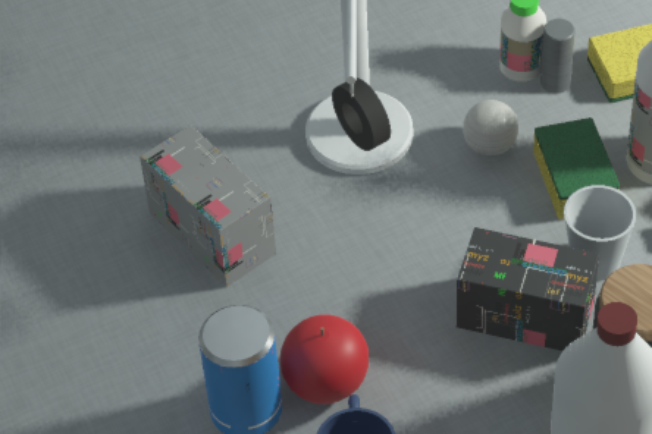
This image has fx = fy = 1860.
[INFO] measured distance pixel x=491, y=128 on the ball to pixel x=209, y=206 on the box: 0.3 m.
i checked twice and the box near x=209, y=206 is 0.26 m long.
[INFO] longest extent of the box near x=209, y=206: 0.26 m.
